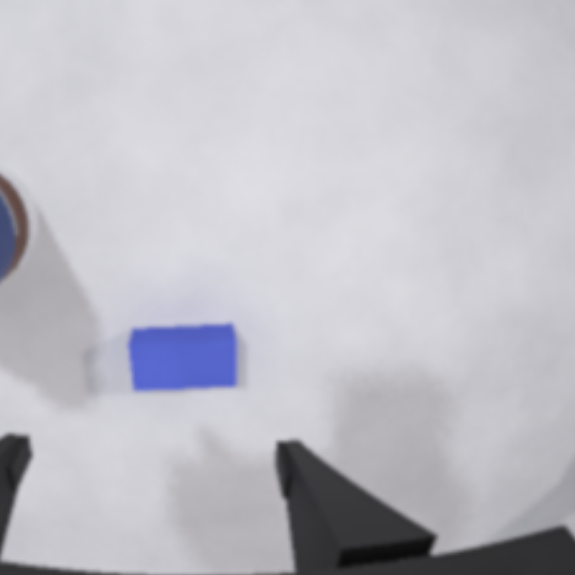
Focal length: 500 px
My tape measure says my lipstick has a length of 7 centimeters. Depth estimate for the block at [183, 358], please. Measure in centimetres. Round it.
That's 23 centimeters.
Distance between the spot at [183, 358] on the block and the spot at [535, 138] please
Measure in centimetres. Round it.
My estimate is 23 centimeters.
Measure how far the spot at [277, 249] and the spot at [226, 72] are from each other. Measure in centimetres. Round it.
That's roughly 9 centimeters.
